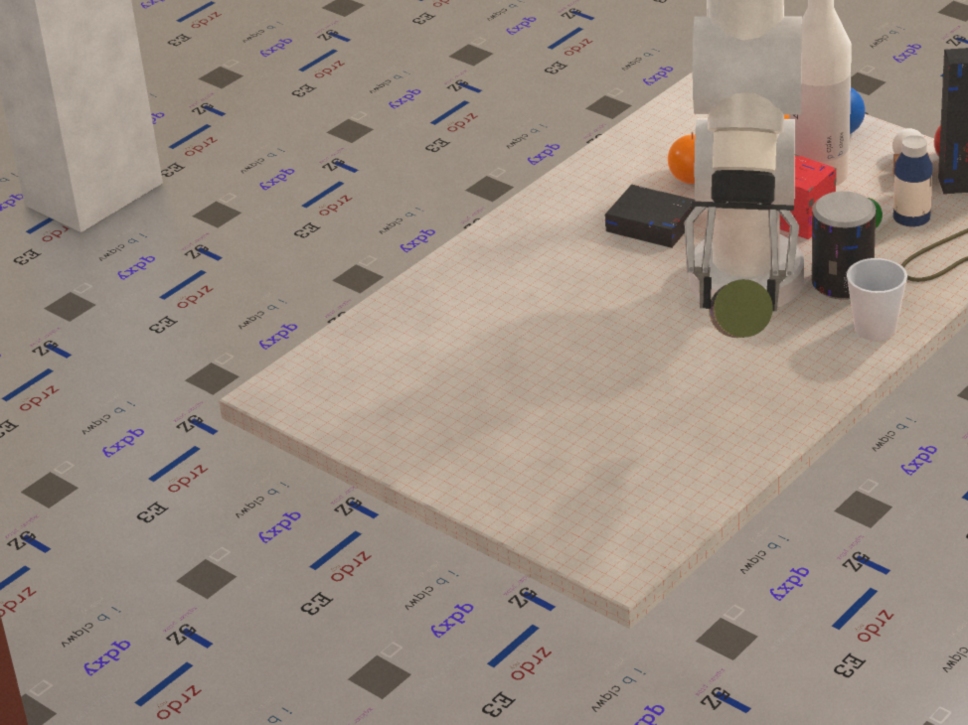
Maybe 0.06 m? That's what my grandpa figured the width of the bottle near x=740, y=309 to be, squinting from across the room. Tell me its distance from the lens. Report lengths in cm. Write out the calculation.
Real span ≈ 6.3 cm
Edge pixels: (711, 308), (772, 308)
Span in the image = 772 - 711 = 61 px
Focal length ≈ 2460 px
Depth = focal length × real span / span in the image = 2460 × 6.3 / 61 = 254.1 cm
